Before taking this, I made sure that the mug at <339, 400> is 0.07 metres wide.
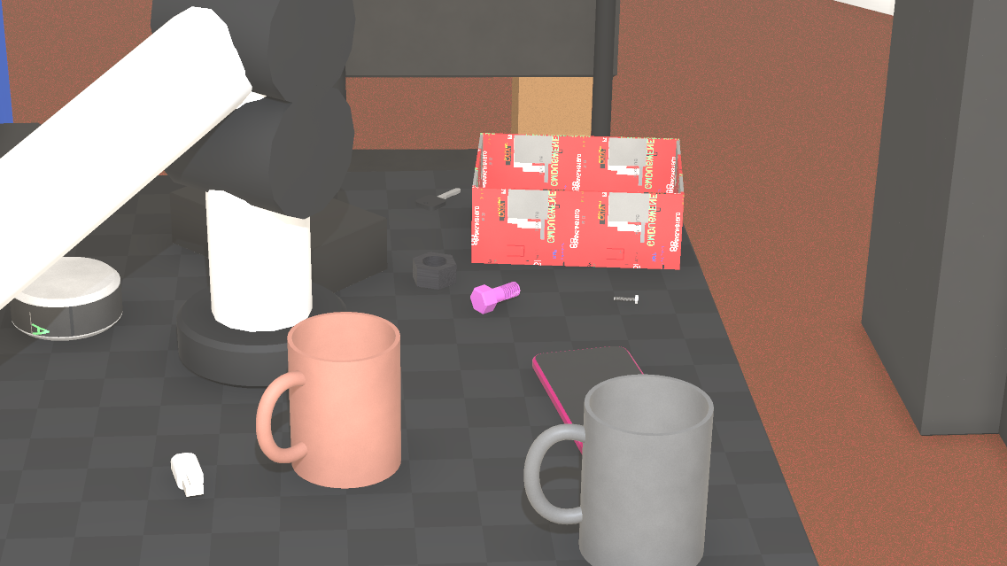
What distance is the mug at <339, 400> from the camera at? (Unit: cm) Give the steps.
True size: about 7.0 cm (your figure)
Edge pixels: (260, 399), (400, 399)
Size in the image = 400 - 260 = 140 px
Focal length: about 2090 px
Distance from the camera = focal length * true size / size in the image = 2090 * 7.0 / 140 = 104.5 cm
